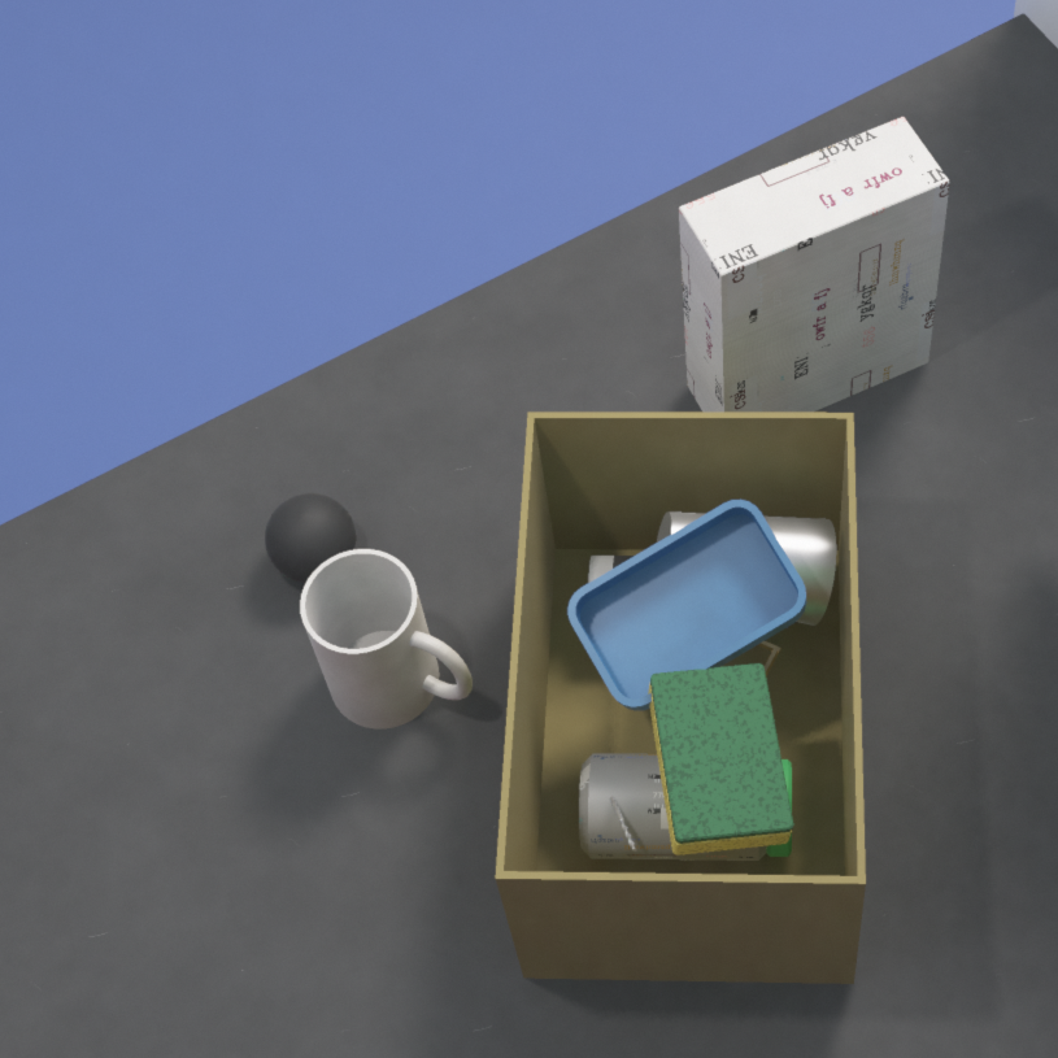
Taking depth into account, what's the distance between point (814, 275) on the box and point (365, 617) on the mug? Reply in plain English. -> It's about 1.2 ft.
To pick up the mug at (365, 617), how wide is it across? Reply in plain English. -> Something like 0.2 ft.
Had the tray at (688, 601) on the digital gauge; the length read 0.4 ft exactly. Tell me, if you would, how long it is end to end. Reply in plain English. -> 0.4 ft end to end.
